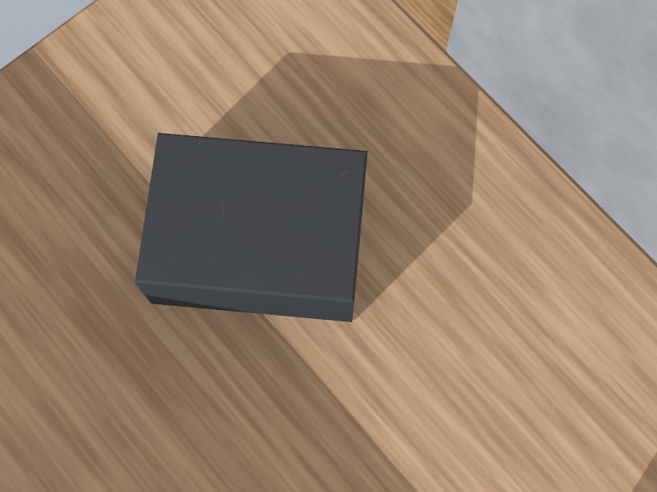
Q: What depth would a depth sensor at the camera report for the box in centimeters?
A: Around 29.3 cm.
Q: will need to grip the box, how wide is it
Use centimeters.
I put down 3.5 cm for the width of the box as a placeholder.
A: Around 6.4 cm.
